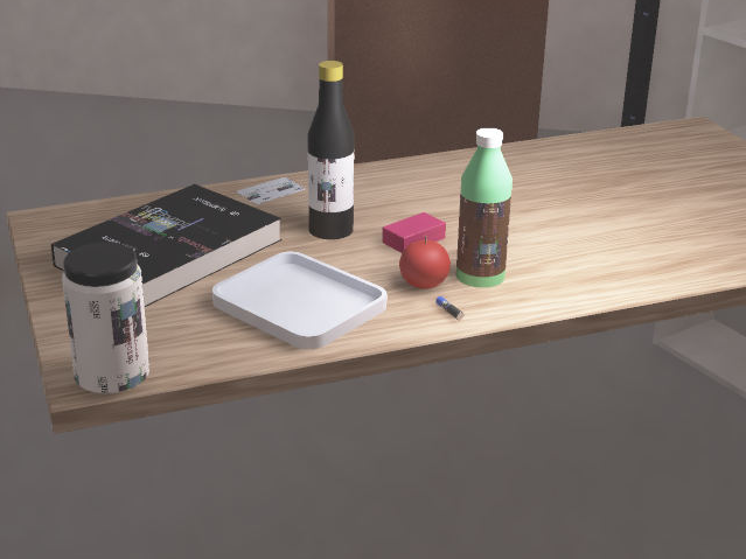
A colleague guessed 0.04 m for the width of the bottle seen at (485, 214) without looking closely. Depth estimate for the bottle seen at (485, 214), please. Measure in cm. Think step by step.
True size ≈ 5.8 cm
Edges: (460, 206), (509, 209)
Size in pixels = √((509 − 460)² + (209 − 206)²) = 49 px
Focal length ≈ 1190 px
Distance from the camera = focal length × true size / size in pixels = 1190 × 5.8 / 49 = 140.9 cm
